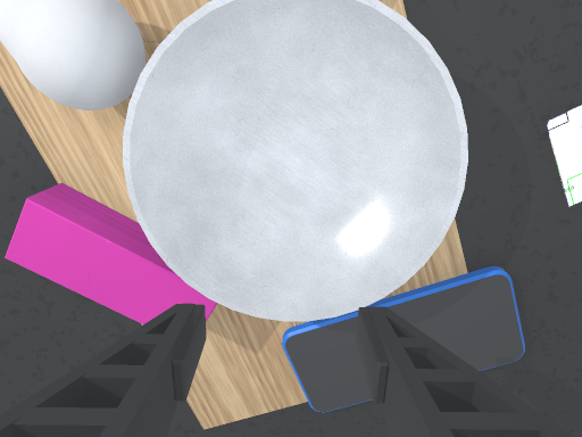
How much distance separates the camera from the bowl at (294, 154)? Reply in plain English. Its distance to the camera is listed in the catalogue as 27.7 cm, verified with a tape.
The distance from the camera to the bowl at (294, 154) is 27.7 cm.
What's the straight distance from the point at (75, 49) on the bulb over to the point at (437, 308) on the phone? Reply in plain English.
The straight-line distance between the point at (75, 49) on the bulb and the point at (437, 308) on the phone is 30.6 cm.
